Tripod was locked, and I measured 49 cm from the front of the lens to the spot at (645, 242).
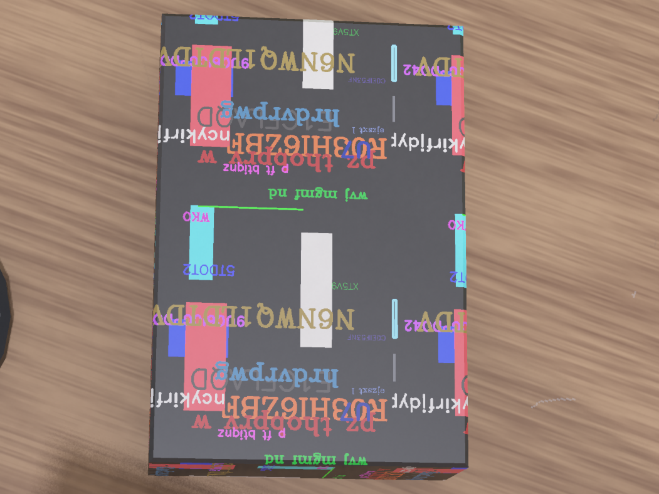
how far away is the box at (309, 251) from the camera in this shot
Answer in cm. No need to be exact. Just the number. 44
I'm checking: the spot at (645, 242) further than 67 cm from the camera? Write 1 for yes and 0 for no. 0
